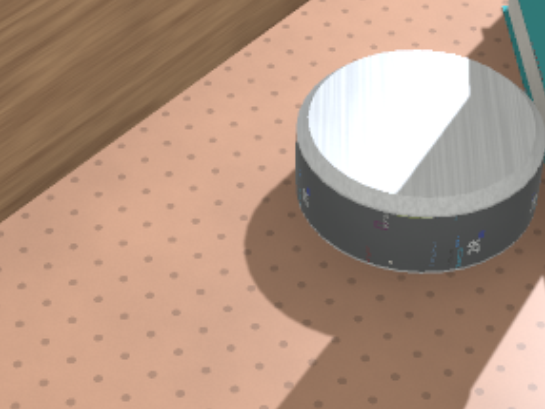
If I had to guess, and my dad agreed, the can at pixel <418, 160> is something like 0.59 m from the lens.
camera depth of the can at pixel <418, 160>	0.47 m
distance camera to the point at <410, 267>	0.47 m
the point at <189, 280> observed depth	0.48 m
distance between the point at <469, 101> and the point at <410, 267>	0.06 m
